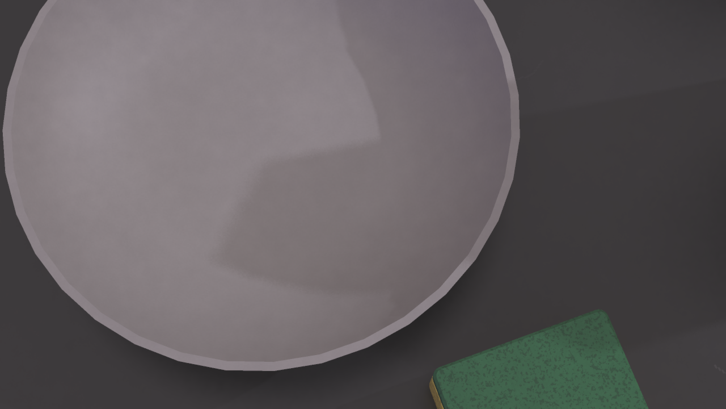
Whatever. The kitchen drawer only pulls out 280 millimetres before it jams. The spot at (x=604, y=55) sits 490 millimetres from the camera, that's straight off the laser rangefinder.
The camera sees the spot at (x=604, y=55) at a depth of 490 millimetres.
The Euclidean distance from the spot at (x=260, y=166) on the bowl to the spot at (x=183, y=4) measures 82 millimetres.
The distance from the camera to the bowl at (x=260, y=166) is 470 millimetres.
